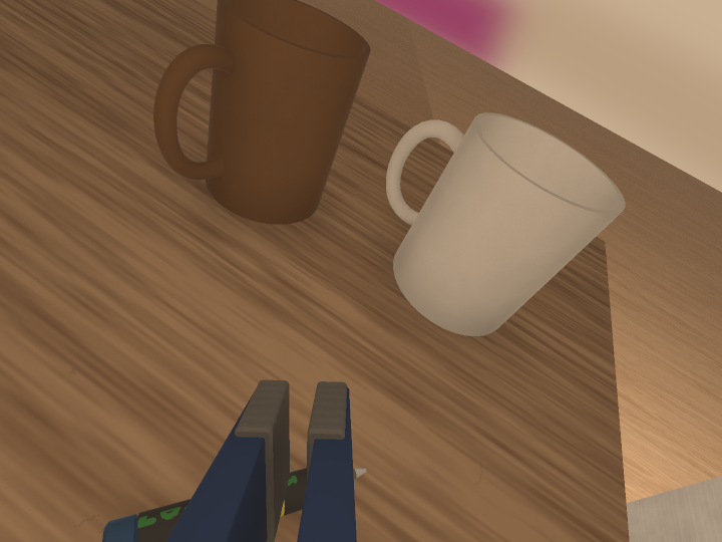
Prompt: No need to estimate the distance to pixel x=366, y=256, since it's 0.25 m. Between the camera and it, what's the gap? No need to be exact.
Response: Depth: 0.25 m.

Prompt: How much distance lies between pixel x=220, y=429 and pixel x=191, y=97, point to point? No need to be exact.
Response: Straight line: 0.27 m.

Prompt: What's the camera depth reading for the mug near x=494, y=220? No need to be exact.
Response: The depth is 0.18 m.

